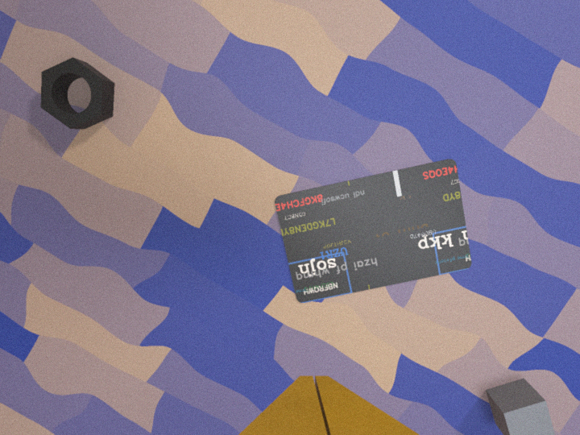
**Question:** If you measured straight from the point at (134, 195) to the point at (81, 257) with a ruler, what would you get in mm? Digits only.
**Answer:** 41

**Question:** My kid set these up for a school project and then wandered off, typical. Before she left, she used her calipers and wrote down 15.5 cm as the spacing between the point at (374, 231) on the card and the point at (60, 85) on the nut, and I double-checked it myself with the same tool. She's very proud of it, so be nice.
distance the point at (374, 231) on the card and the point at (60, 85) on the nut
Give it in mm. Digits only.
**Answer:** 155

